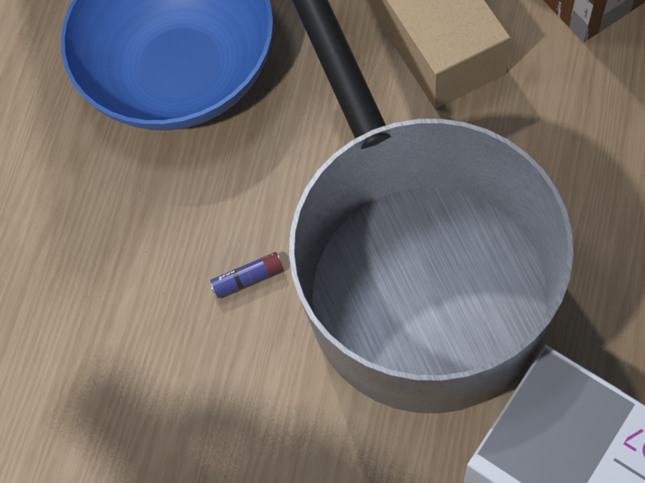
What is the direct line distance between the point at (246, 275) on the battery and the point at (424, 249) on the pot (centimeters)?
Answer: About 12.4 centimeters.
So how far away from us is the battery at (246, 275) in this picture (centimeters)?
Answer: About 72.2 centimeters.
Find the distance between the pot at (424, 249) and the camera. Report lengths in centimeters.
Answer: About 72.8 centimeters.
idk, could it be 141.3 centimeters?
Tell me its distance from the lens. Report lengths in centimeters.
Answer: About 72.8 centimeters.
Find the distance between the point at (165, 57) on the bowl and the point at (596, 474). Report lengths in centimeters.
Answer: About 44.1 centimeters.
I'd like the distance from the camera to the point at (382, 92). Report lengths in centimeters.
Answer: About 78.3 centimeters.
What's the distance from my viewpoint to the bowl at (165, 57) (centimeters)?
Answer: About 80.7 centimeters.
